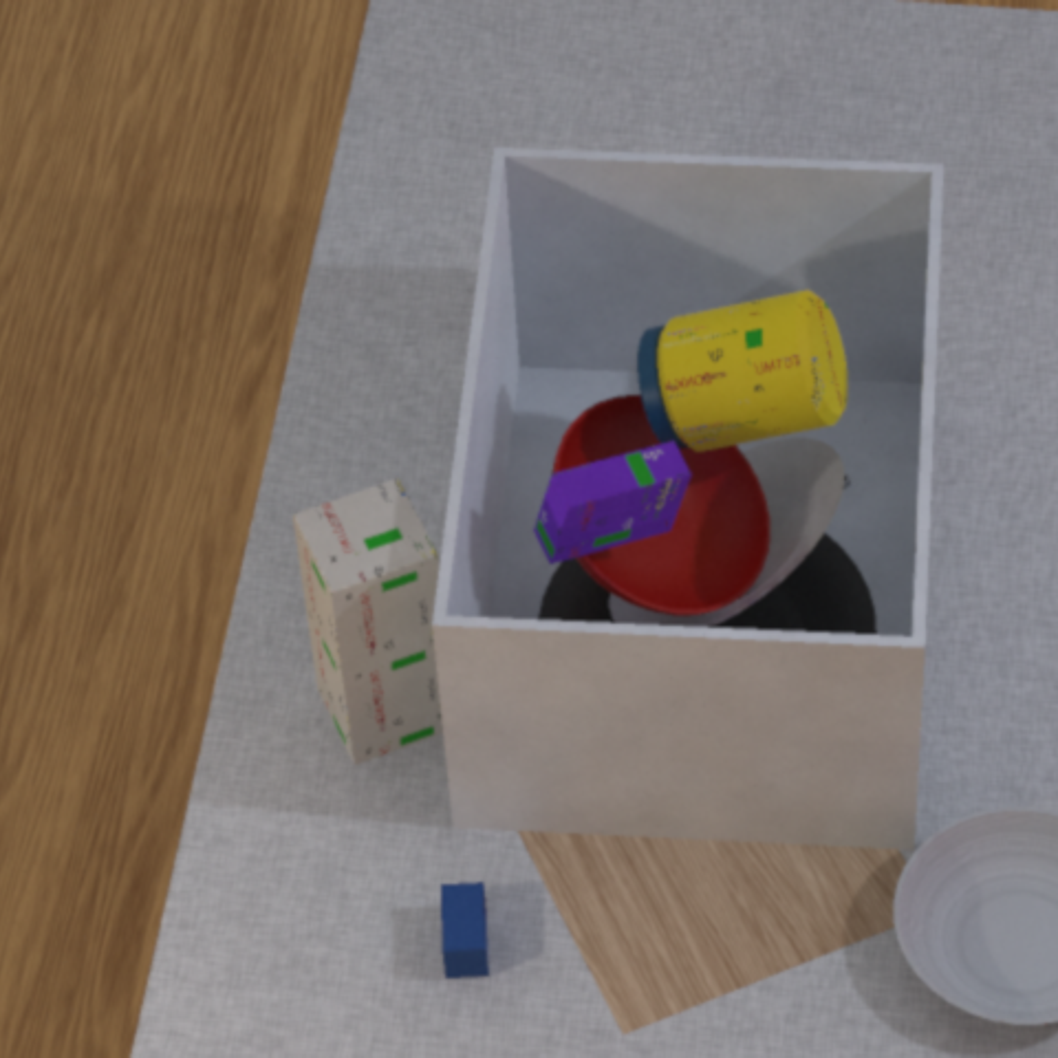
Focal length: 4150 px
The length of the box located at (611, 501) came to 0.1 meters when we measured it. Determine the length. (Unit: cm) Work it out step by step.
Real size ≈ 10.0 cm, as given
There's nothing to calculate: the length is 10.0 cm.
